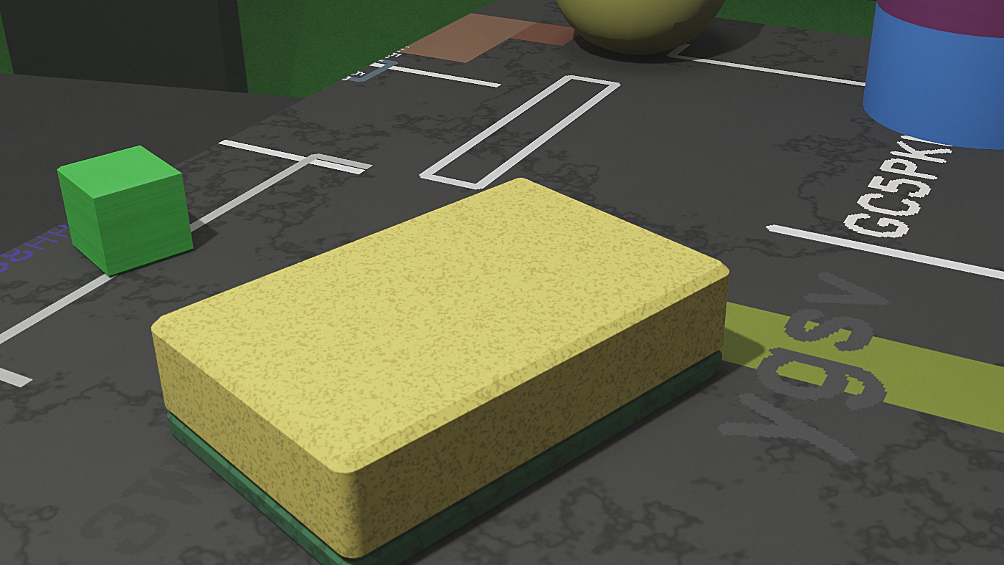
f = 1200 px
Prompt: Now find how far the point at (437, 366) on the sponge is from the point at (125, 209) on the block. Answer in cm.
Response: 13.8 centimetres

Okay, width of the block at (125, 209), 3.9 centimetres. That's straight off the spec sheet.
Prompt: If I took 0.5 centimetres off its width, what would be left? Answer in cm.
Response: 3.4 centimetres

